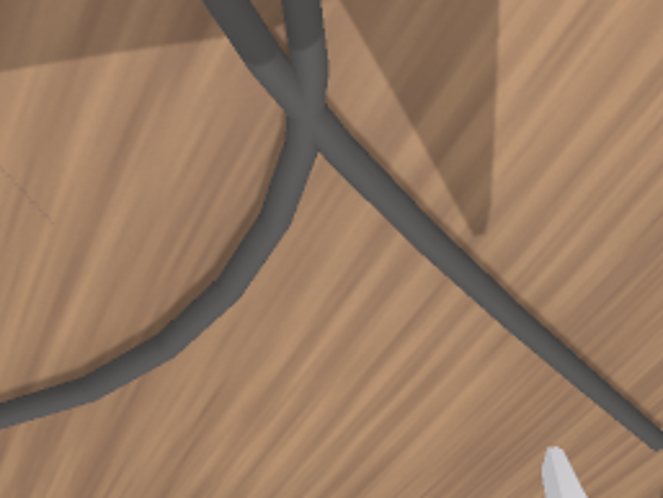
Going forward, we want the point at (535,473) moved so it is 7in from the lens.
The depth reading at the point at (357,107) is 5in.
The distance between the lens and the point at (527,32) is 5in.
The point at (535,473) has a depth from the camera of 9in.
